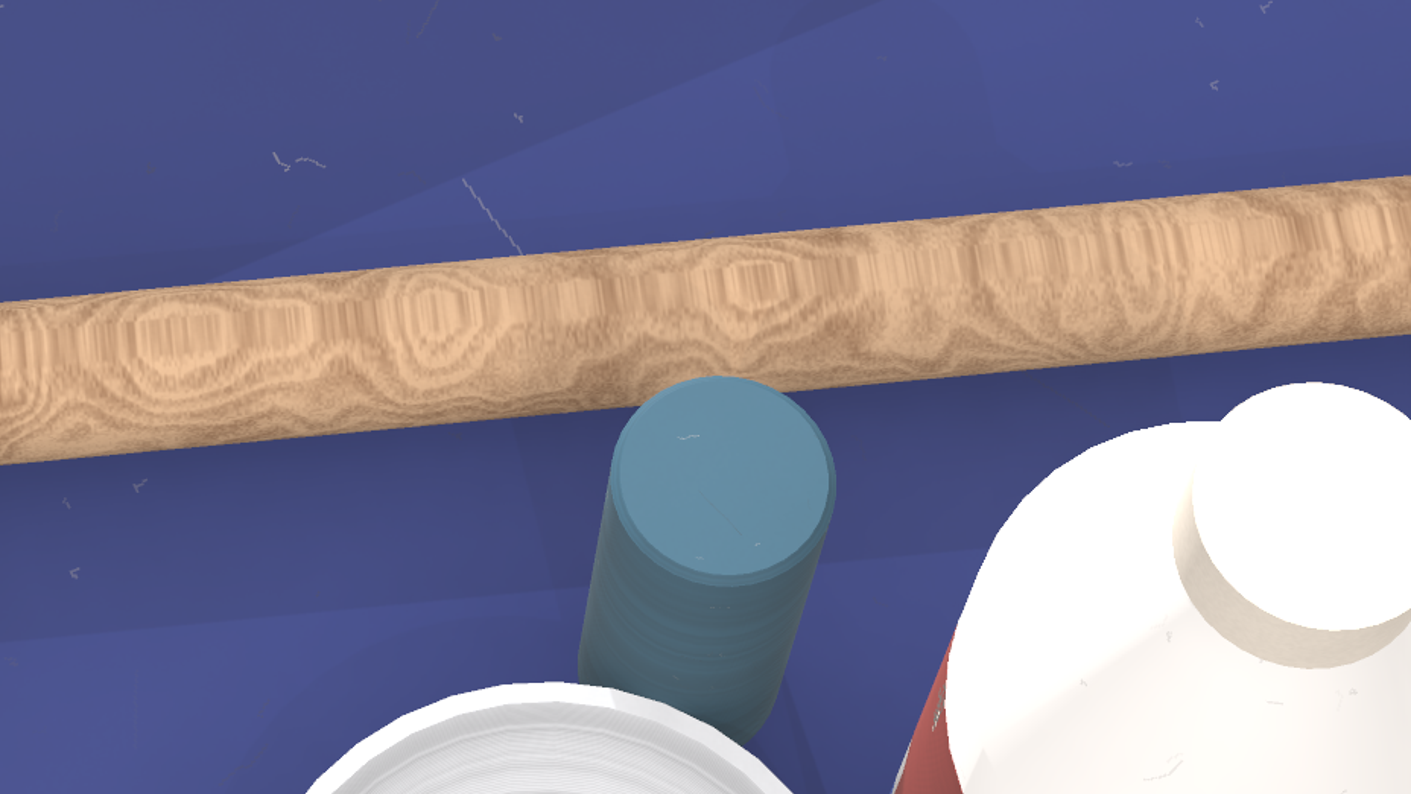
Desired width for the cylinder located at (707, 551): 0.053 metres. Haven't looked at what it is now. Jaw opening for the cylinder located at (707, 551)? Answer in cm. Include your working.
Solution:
Distance ≈ 61.7 cm
Edge pixels: (602, 519), (810, 582)
Size in pixels = √((810 − 602)² + (582 − 519)²) = 217 px
Focal length ≈ 4470 px
Real size = distance × size in pixels ÷ focal length = 61.7 × 217 ÷ 4470 = 3.0 cm
